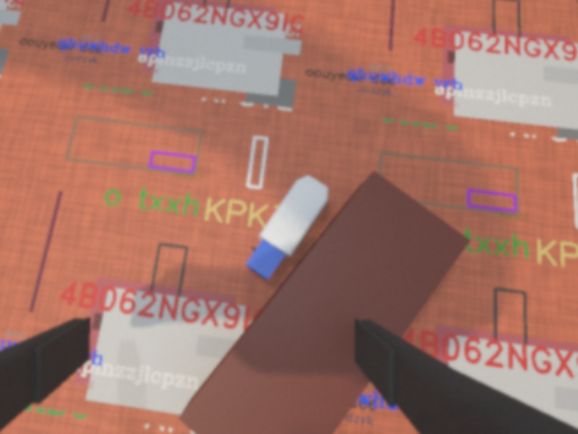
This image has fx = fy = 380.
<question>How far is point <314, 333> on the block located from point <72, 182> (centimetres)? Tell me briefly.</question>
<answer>The Euclidean distance from point <314, 333> on the block to point <72, 182> measures 15.4 cm.</answer>
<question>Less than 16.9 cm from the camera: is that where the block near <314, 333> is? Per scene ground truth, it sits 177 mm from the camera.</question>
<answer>No.</answer>
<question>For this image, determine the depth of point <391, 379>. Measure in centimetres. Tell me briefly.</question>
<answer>The camera sees point <391, 379> at a depth of 13.2 cm.</answer>
